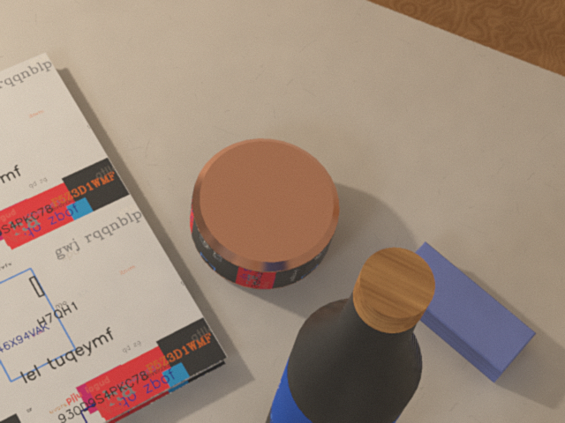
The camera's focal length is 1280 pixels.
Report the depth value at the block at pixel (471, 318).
729 mm.

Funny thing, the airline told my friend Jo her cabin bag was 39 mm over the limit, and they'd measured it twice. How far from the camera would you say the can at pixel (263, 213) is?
725 mm.

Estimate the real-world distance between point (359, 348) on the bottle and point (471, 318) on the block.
211 mm.

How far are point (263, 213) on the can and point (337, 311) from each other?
179 mm.

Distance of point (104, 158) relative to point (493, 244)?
239 mm.

